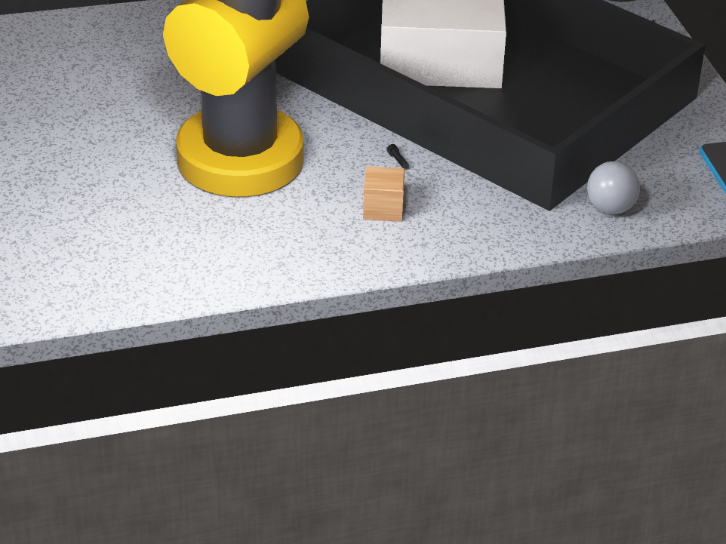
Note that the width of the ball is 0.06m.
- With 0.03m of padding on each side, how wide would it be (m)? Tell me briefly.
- That would be 0.12m.
